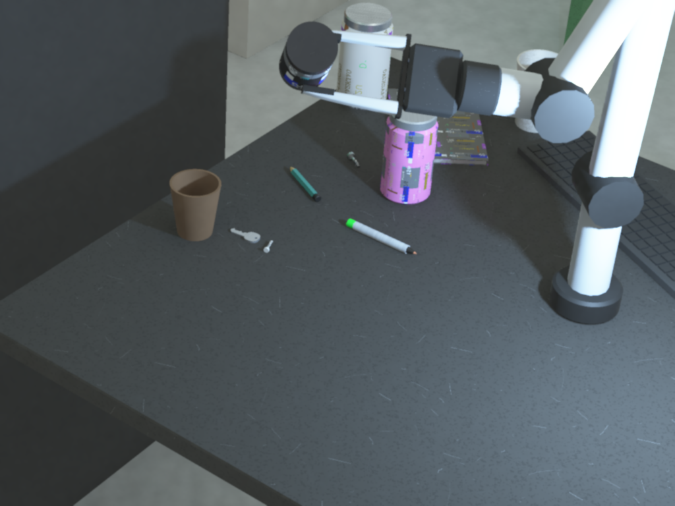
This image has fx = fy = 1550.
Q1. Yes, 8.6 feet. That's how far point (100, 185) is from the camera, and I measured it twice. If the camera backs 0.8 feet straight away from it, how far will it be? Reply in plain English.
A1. Going by the figure you gave, it's 9.4 feet.

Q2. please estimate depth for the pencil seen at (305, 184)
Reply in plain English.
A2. That's 7.2 feet.

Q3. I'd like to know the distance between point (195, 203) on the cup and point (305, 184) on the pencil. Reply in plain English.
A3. Straight line: 0.7 feet.

